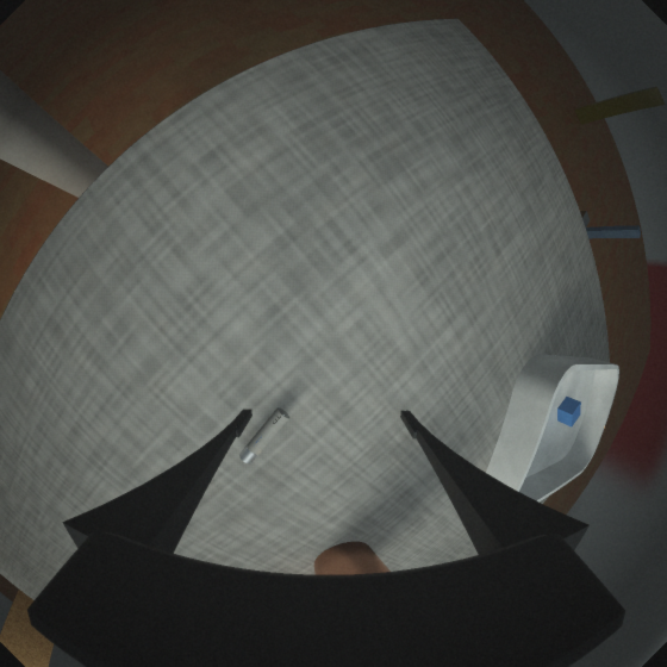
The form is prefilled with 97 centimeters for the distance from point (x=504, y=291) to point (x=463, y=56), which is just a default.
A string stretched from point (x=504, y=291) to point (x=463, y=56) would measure 26 centimeters.
